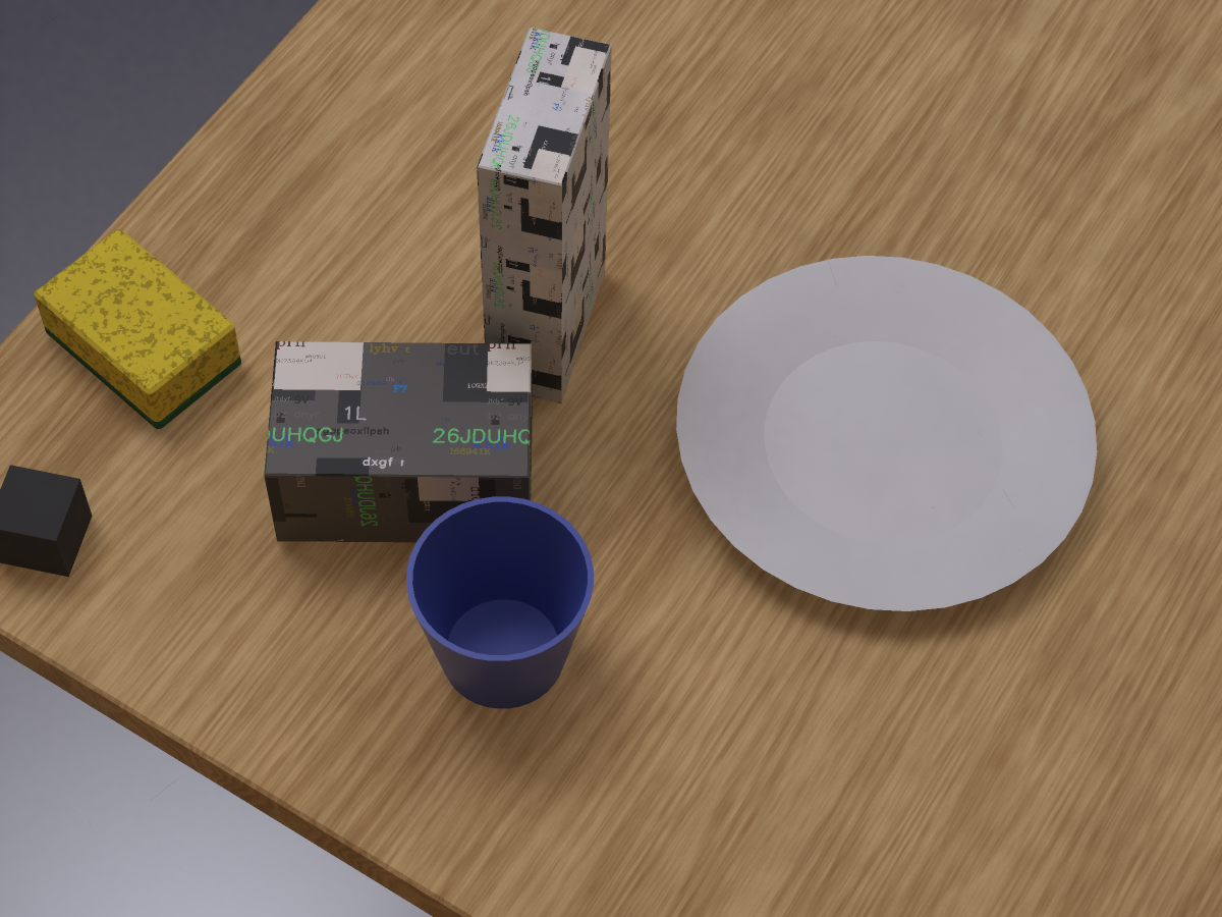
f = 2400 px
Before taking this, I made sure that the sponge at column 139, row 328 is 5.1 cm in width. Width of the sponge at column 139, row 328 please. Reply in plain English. The true width of the sponge at column 139, row 328 is 5.1 cm.
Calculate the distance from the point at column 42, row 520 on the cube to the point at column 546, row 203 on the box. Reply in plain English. A string stretched from the point at column 42, row 520 on the cube to the point at column 546, row 203 on the box would measure 22.6 cm.
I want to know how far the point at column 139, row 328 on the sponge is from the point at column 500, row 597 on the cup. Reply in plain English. The vector from the point at column 139, row 328 on the sponge to the point at column 500, row 597 on the cup has a length of 18.1 cm.
